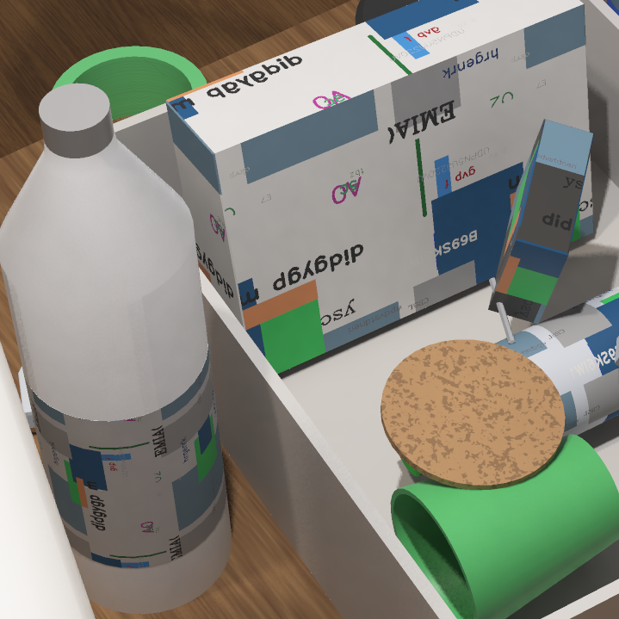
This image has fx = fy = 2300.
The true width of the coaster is 9.3cm.
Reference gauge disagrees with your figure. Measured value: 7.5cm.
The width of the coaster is 7.5cm.
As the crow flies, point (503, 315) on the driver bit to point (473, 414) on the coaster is 7cm.
